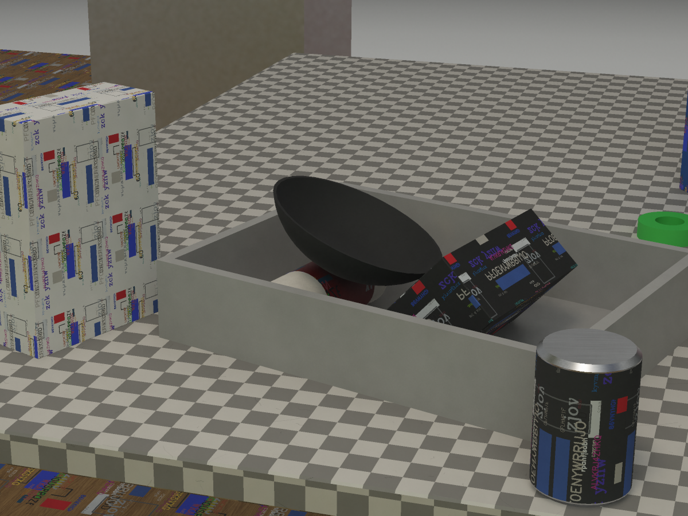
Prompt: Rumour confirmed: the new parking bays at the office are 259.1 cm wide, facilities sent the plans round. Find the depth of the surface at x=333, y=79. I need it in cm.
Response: 235 cm

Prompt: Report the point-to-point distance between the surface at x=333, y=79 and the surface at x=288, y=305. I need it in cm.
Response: 117.9 cm

